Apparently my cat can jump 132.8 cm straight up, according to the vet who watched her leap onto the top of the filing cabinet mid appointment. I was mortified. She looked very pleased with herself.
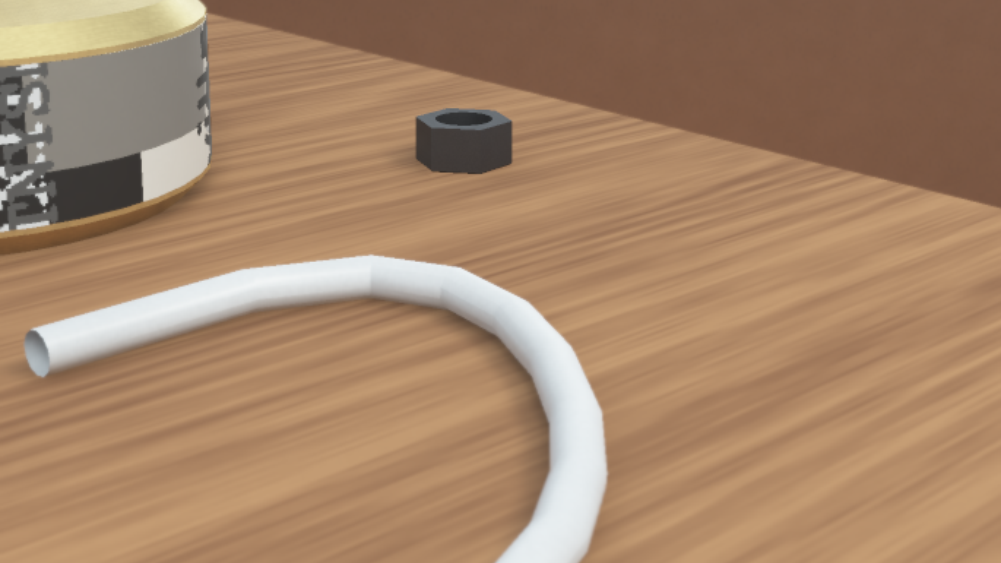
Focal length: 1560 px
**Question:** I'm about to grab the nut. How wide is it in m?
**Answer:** 0.018 m

